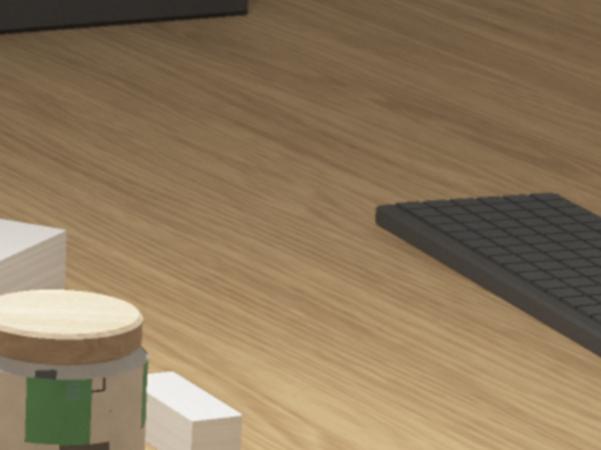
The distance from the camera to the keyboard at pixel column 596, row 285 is 8.2 ft.
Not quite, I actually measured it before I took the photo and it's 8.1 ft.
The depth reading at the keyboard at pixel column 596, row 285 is 8.1 ft.
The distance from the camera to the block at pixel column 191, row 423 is 7 ft.
